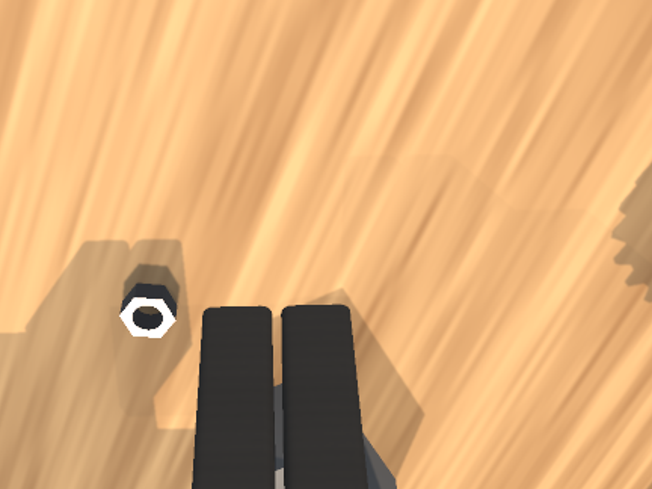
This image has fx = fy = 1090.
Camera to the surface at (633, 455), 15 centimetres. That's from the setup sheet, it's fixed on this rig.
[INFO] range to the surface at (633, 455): 15 centimetres
